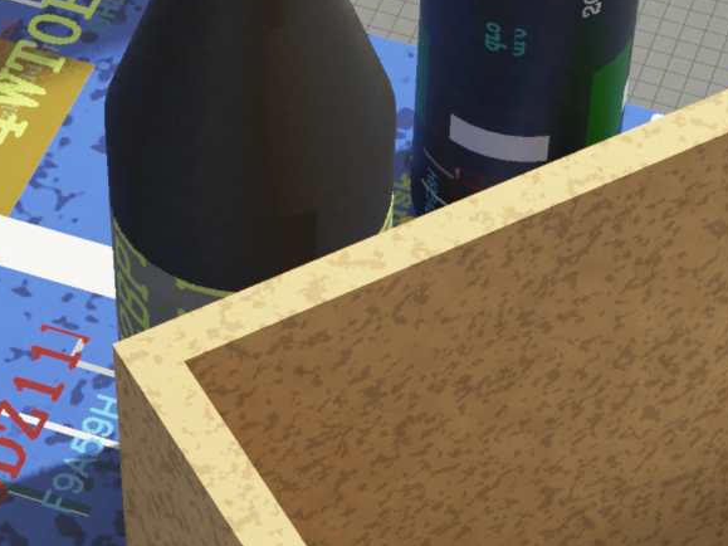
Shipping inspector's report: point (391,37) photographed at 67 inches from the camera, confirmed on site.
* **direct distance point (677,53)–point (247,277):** 44.5 inches.
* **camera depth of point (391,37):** 67 inches.
